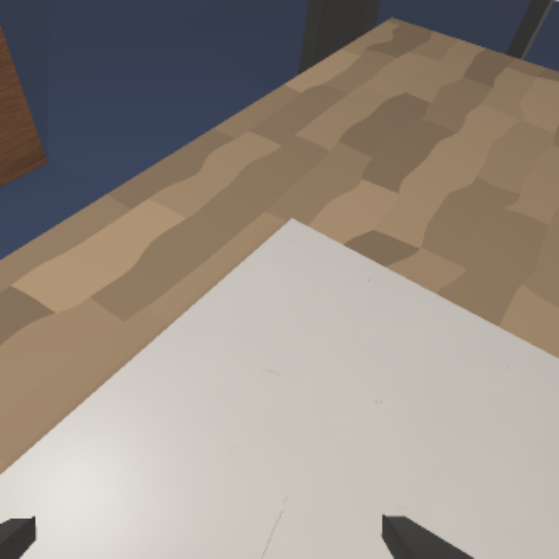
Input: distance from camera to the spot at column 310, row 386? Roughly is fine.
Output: 27 centimeters
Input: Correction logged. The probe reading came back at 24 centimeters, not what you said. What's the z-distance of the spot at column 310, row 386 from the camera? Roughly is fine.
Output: 24 centimeters
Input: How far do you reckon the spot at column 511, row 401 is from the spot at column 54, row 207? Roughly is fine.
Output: 141 centimeters
